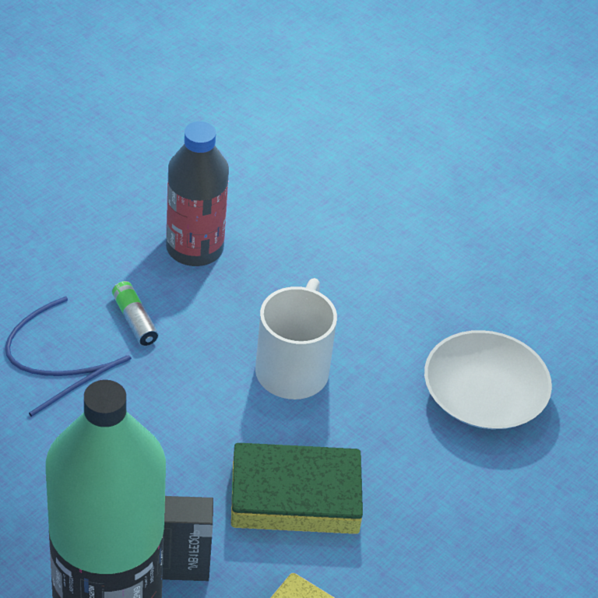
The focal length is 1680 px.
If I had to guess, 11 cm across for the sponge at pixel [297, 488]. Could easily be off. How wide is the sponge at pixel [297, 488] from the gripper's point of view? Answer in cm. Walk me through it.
Distance ≈ 148.2 cm
Opposite edges: (295, 530), (299, 446)
Size in pixels = √((299 − 295)² + (530 − 446)²) = 84 px
True size = distance × size in pixels / focal length = 148.2 × 84 / 1680 = 7.4 cm
